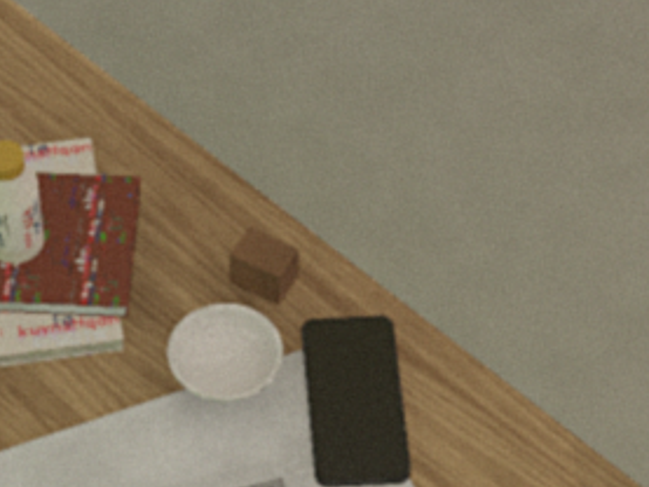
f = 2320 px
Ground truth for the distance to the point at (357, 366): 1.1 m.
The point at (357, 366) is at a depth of 1.1 m.
